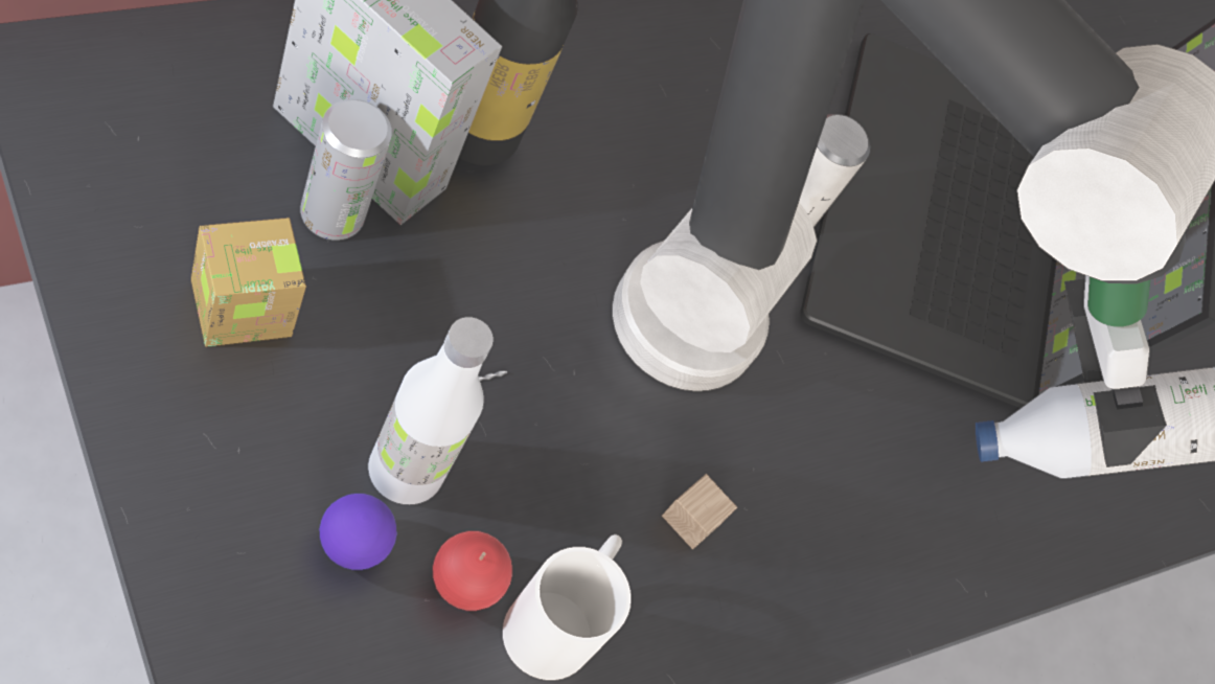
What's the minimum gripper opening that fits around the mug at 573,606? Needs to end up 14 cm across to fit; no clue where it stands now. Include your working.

Depth ≈ 125.8 cm
Edge pixels: (538, 571), (607, 640)
Span in the image = √((607 − 538)² + (640 − 571)²) = 98 px
Focal length ≈ 1660 px
Physical span = depth × span in the image ÷ focal length = 125.8 × 98 ÷ 1660 = 7.4 cm
